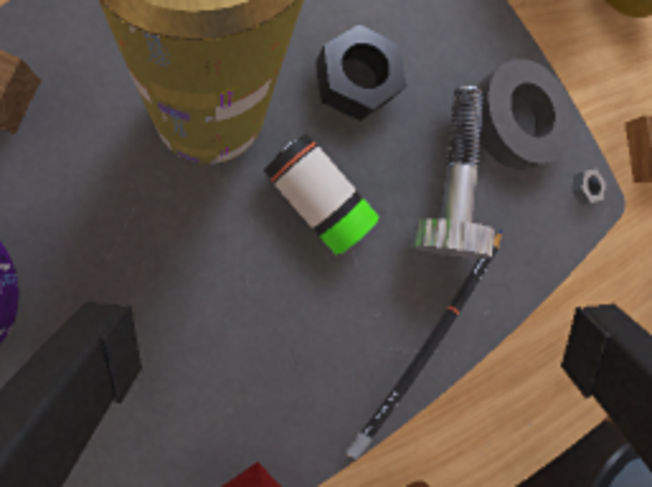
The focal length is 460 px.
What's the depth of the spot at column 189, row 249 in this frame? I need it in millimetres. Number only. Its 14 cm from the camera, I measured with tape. 140
